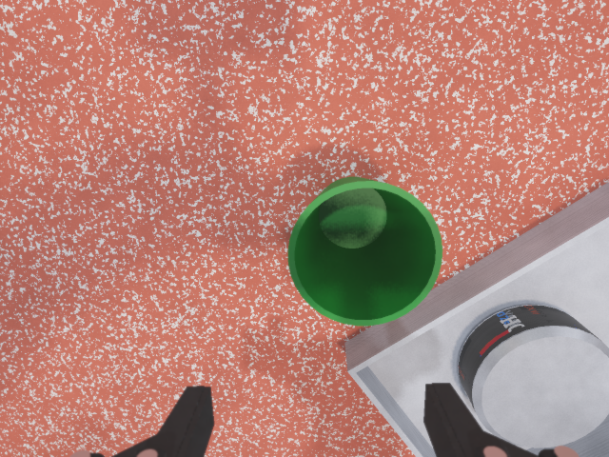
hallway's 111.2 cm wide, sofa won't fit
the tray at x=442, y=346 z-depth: 27 cm
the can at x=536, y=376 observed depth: 23.4 cm
